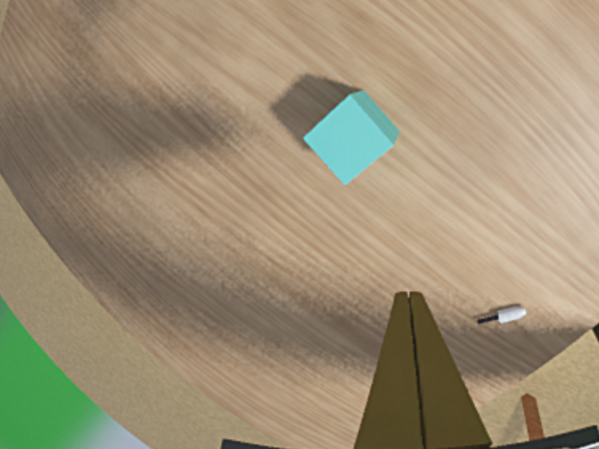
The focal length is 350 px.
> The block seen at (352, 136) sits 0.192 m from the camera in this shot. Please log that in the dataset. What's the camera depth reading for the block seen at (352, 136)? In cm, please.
19.2 centimetres
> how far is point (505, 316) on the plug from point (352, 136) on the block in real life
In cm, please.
19.5 centimetres
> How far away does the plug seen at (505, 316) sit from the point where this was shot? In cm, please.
24.7 centimetres
